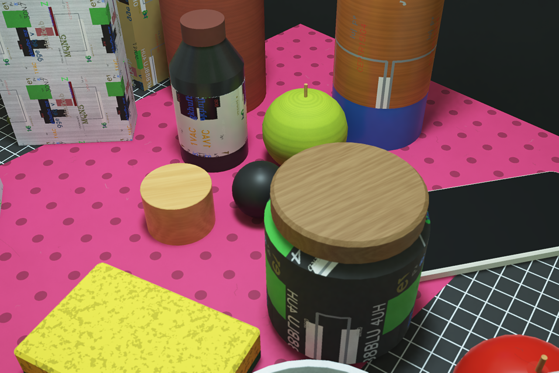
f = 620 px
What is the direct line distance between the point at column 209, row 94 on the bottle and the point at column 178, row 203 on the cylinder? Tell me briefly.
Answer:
3.2 inches
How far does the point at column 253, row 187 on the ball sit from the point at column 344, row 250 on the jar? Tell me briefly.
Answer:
Looks like 5.3 inches.
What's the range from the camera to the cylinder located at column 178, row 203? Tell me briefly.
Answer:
The depth is 15.5 inches.
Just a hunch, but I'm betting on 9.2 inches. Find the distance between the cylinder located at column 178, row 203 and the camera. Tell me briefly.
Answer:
It's 15.5 inches away.
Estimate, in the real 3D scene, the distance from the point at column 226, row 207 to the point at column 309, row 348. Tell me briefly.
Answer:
I get 5.5 inches.
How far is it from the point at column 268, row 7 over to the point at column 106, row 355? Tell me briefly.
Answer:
I'd say 26.2 inches.
